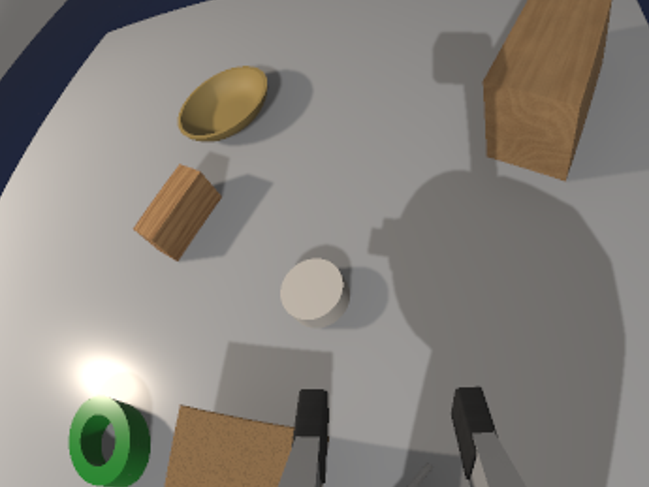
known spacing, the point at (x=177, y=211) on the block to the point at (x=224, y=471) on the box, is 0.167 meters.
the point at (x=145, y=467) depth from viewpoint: 0.23 meters.
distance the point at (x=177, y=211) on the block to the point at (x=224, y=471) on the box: 0.167 meters.
